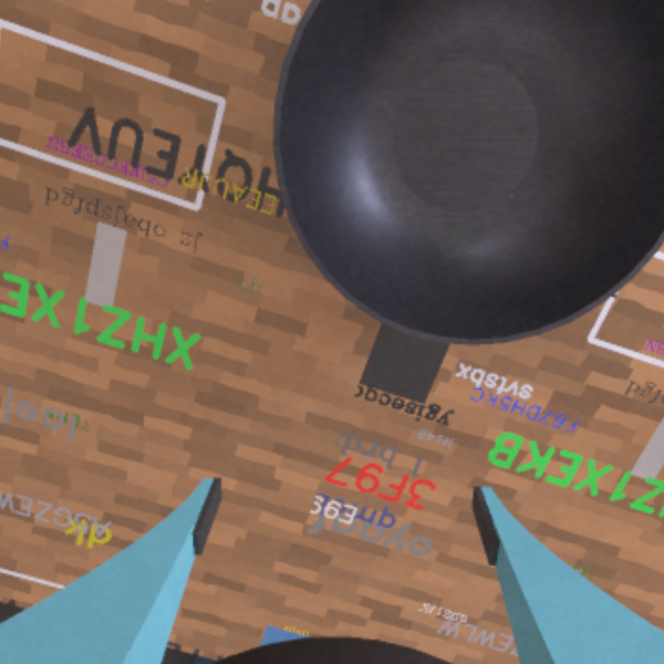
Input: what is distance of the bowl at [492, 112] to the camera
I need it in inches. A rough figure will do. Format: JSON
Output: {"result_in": 12}
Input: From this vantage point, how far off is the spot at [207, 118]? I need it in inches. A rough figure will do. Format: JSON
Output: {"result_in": 12}
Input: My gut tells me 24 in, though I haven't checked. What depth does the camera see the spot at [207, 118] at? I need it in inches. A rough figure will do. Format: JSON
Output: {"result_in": 12}
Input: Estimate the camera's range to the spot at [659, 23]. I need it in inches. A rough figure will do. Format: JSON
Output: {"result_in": 9}
